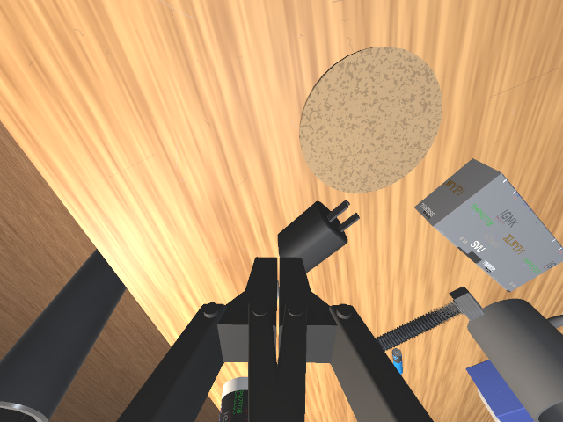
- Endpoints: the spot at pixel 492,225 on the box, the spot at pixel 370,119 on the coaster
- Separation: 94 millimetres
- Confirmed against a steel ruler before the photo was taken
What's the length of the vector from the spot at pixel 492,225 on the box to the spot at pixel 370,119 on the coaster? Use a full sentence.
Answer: The 3D distance between the spot at pixel 492,225 on the box and the spot at pixel 370,119 on the coaster comes to 94 millimetres.
